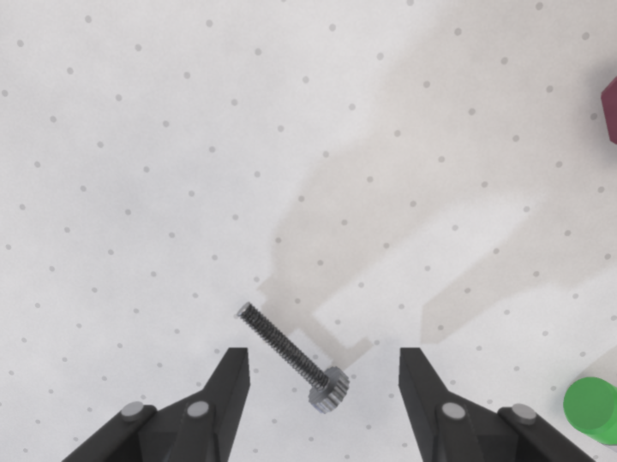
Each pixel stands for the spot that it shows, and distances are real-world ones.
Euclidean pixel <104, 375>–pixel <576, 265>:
162 millimetres.
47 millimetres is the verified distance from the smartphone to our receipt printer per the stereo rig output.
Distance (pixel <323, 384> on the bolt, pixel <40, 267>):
101 millimetres.
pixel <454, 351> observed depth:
119 millimetres.
